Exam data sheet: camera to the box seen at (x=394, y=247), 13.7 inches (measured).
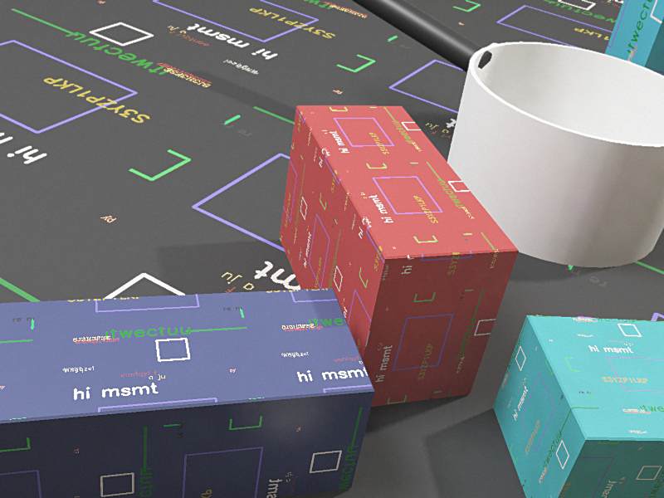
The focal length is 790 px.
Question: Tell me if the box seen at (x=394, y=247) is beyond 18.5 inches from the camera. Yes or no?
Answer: no

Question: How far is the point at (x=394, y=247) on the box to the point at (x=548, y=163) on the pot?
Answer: about 7.6 inches

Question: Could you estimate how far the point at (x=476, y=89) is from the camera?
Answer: about 20.8 inches

